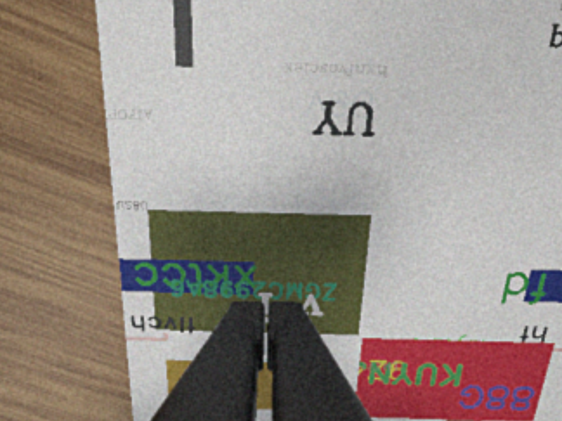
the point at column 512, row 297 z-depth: 14.7 cm
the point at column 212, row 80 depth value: 12.1 cm
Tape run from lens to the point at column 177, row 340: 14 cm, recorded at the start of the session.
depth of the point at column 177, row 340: 14 cm
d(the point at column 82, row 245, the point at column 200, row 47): 6.3 cm
